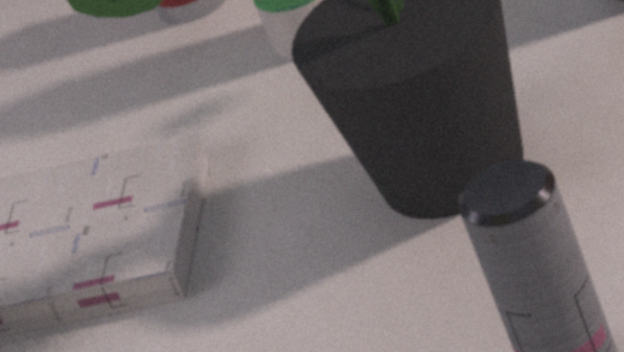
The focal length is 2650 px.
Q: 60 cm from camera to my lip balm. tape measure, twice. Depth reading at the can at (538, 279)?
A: About 139 cm
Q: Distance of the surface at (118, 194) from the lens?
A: About 171 cm
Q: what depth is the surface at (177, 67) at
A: About 186 cm
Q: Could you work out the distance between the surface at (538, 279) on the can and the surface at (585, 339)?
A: About 5 cm
